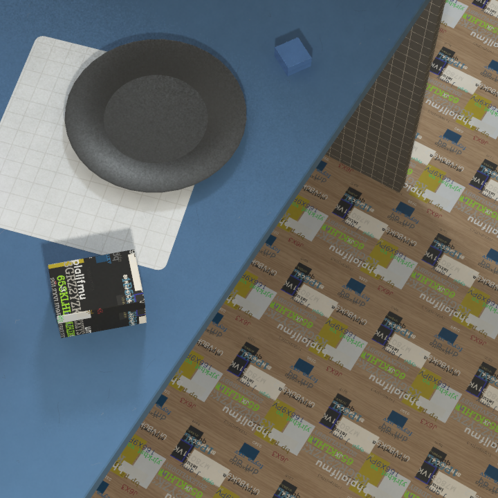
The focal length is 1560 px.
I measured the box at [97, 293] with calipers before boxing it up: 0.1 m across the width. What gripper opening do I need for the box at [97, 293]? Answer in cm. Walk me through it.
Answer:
Physical size = 10.0 cm, as given
So the width is 10.0 cm.
